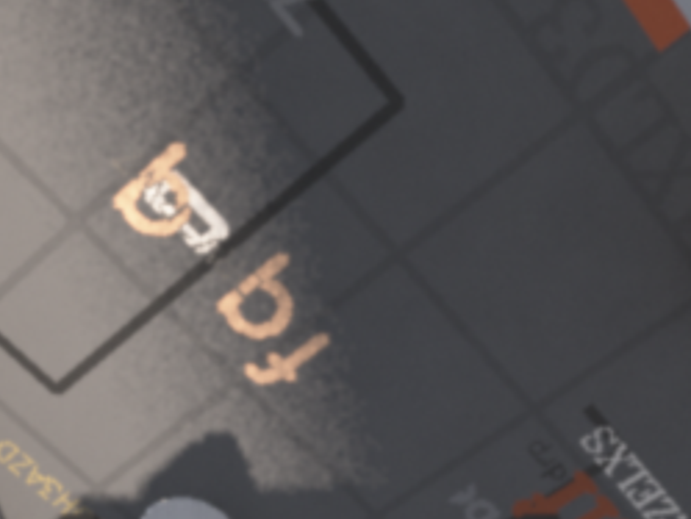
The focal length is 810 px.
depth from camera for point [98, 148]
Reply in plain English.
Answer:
That's 0.146 meters.
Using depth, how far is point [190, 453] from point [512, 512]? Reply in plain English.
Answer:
About 0.066 meters.
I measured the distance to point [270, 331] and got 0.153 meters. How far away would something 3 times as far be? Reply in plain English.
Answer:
Going by the figure you gave, it's 0.459 meters.
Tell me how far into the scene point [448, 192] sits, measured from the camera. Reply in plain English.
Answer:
0.139 meters.
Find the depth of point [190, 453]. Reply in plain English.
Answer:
It's 0.165 meters away.
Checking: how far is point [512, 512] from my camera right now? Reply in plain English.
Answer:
0.159 meters from the camera.
